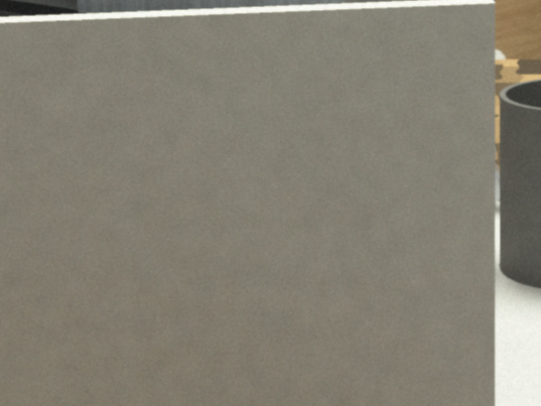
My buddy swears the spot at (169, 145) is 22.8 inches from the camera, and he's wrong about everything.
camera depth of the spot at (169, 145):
20.1 inches
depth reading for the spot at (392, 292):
20.7 inches
